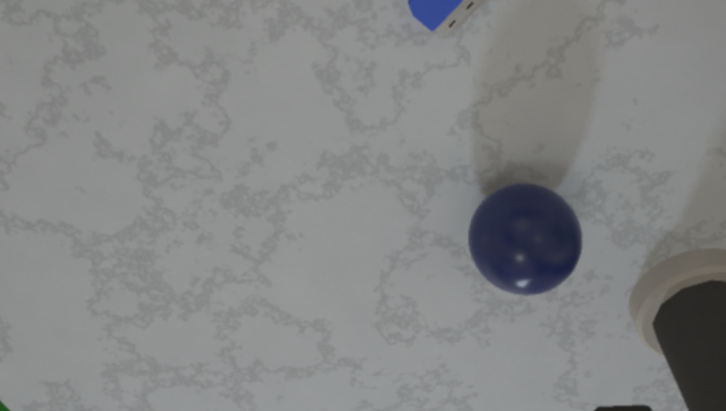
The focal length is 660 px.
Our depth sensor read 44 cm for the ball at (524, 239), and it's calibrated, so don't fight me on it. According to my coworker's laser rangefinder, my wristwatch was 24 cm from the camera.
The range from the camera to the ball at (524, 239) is 44 cm.
